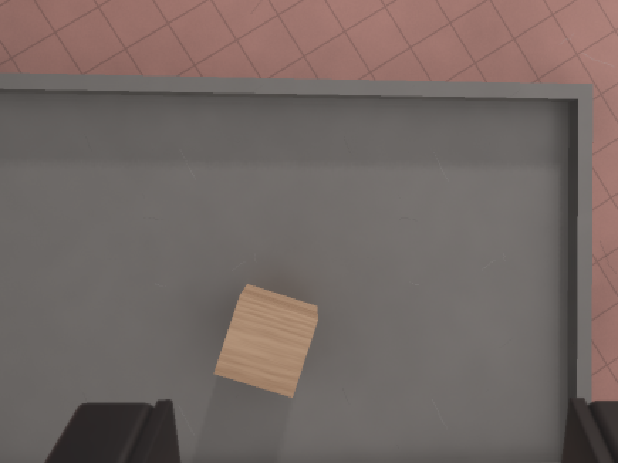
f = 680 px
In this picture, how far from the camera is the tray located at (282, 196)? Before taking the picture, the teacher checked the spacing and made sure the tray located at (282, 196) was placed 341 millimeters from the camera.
341 millimeters

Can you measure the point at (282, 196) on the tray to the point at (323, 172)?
24 millimeters

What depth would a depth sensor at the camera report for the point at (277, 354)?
309 millimeters

